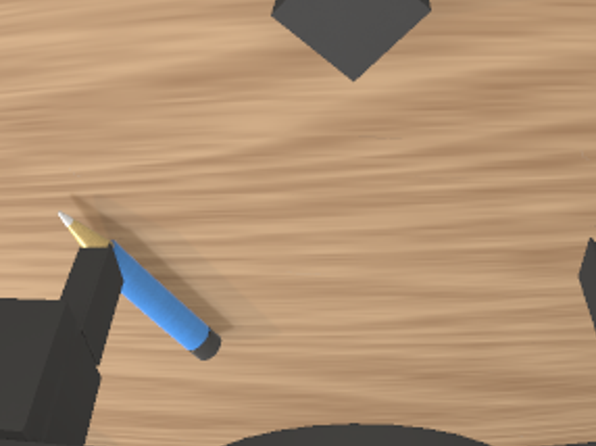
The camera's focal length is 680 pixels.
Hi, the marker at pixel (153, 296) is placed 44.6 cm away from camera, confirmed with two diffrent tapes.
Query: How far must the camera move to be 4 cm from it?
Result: 40.6 cm
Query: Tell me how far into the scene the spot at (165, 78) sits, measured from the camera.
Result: 35.8 cm
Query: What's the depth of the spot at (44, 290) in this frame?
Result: 48.2 cm
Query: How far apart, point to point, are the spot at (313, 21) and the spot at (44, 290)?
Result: 31.1 cm
